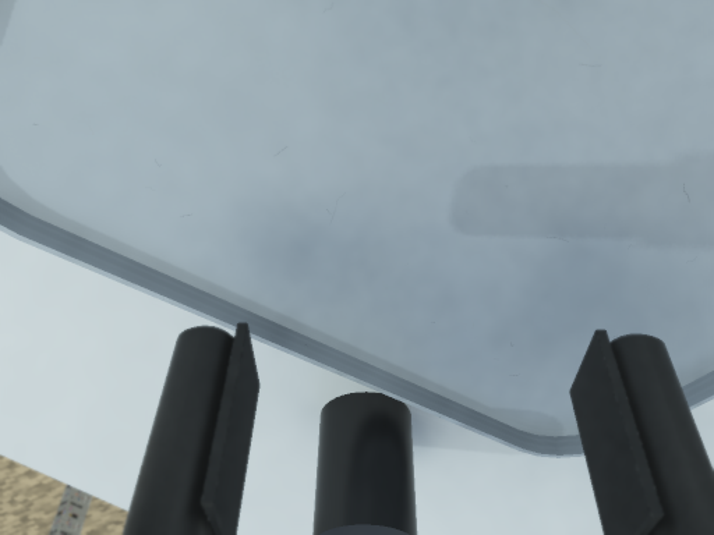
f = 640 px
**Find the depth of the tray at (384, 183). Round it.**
16 cm

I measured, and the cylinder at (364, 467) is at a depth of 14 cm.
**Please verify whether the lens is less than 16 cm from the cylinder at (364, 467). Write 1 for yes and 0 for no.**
1

